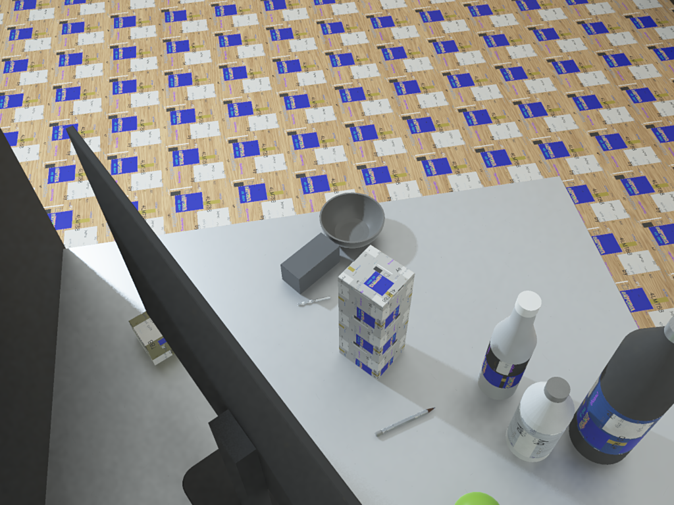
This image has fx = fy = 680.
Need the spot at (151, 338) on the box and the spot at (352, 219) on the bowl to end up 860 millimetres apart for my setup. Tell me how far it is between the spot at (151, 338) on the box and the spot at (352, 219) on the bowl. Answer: Roughly 415 millimetres.
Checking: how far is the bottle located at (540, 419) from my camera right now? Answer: The camera is 882 millimetres from the bottle located at (540, 419).
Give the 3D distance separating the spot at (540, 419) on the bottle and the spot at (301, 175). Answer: About 1582 millimetres.
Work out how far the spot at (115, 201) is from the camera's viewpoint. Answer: That's 652 millimetres.
